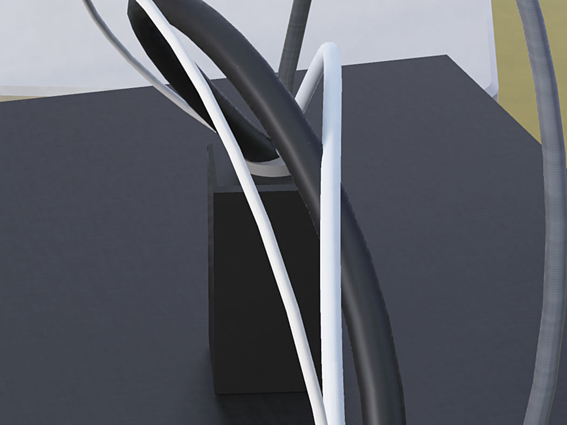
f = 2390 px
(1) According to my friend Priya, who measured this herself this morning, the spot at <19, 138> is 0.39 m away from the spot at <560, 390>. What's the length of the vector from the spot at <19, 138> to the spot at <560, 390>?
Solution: 0.39 m.
